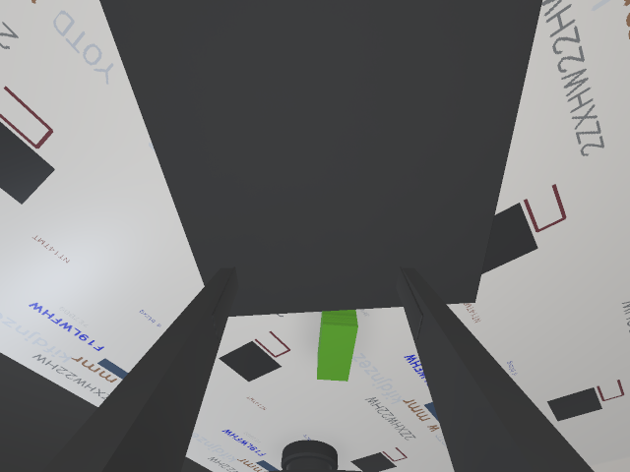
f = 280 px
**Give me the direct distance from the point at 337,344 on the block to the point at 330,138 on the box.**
Just about 21.2 cm.

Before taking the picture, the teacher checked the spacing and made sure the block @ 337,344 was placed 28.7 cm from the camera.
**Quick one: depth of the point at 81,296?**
Depth: 30.9 cm.

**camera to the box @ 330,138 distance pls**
Depth: 15.4 cm.

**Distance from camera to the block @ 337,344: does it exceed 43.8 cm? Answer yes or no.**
No

